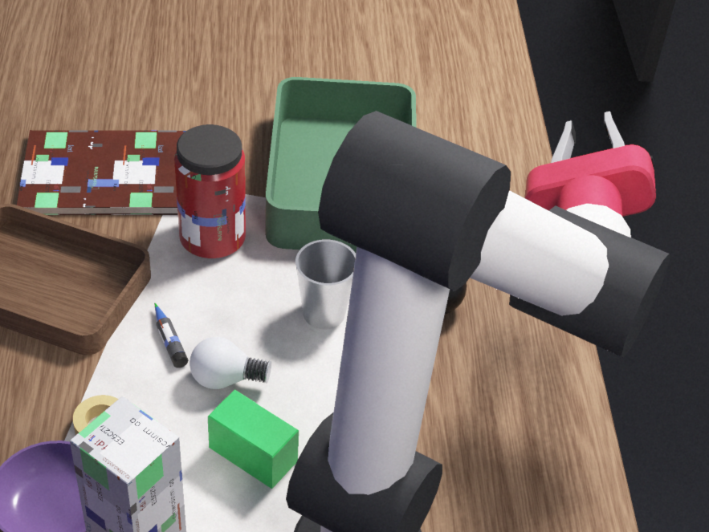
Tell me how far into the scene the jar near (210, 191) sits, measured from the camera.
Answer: Approx. 1.447 meters.
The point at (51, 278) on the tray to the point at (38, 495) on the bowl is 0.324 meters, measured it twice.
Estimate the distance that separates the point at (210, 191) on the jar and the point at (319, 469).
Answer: Approx. 0.469 meters.
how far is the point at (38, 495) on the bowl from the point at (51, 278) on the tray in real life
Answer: 0.324 meters.
